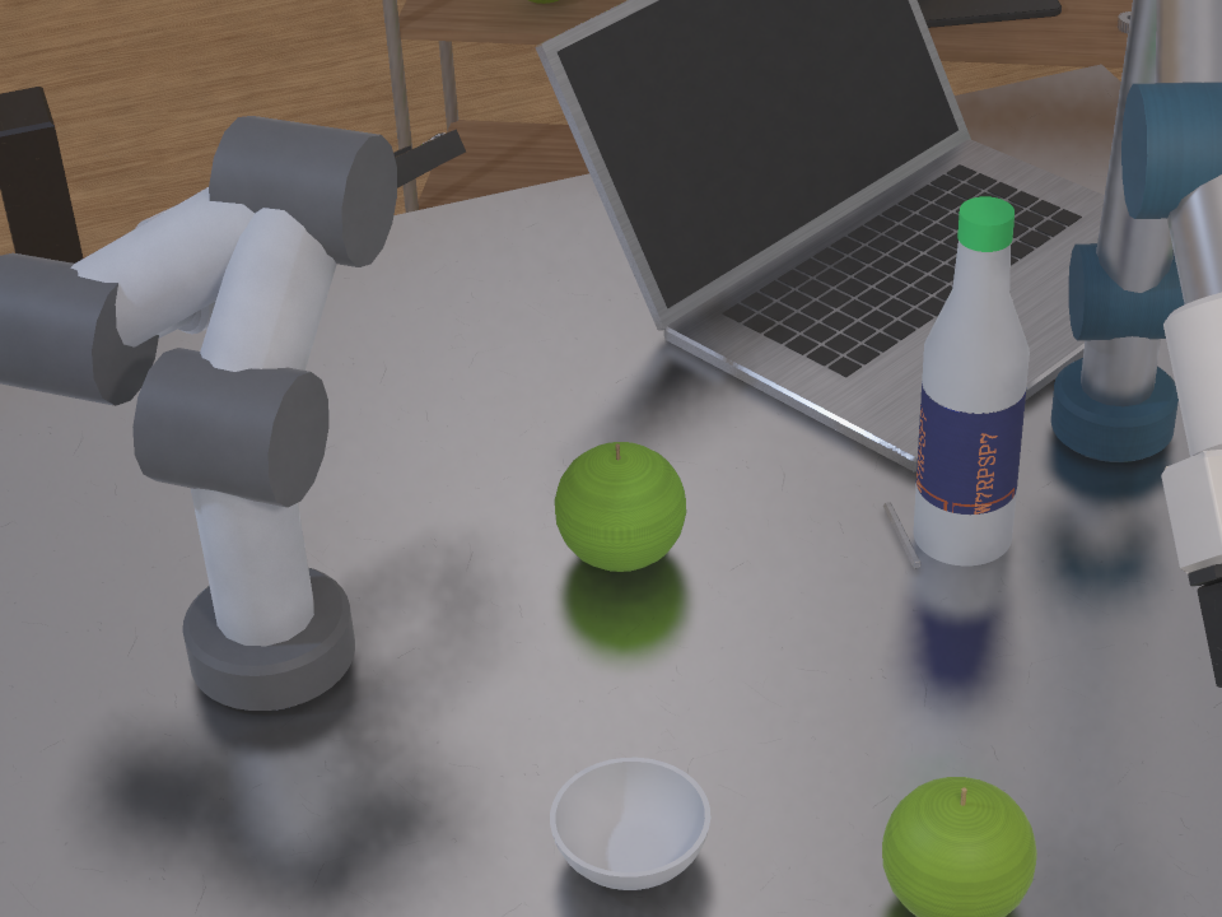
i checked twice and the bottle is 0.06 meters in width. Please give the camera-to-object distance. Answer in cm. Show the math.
Physical size = 6.0 cm (your figure)
Opposite edges: (923, 376), (1026, 386)
Size in pixels = √((1026 - 923)² + (386 - 376)²) = 103 px
Focal length ≈ 2260 px
Distance = focal length · physical size / size in pixels = 2260 · 6.0 / 103 = 131.7 cm
